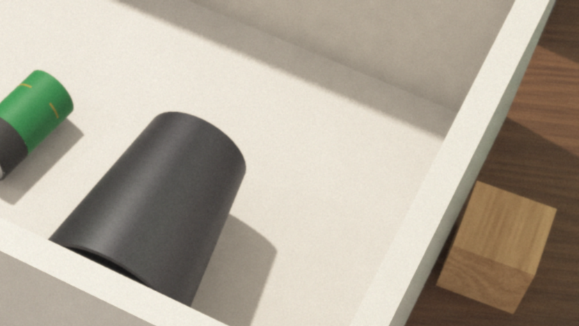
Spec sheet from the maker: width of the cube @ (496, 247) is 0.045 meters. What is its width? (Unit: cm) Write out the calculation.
Physical size ≈ 4.5 cm (your figure)
So the width is 4.5 cm.
